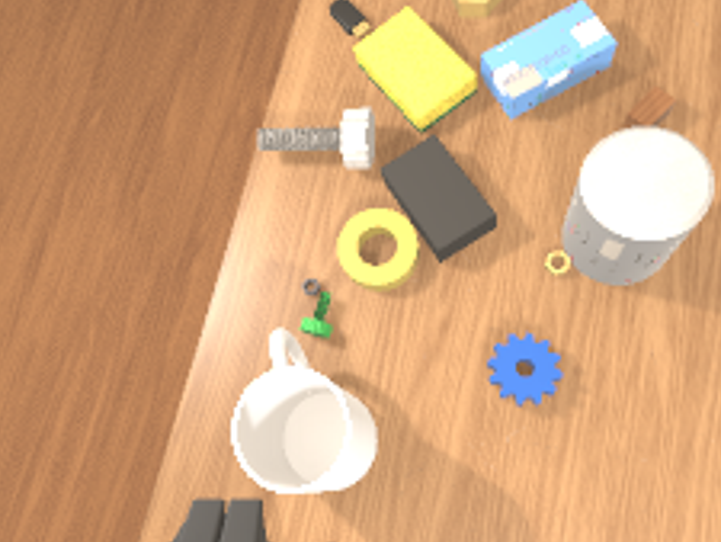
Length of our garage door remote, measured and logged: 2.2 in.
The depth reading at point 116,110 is 57.6 in.
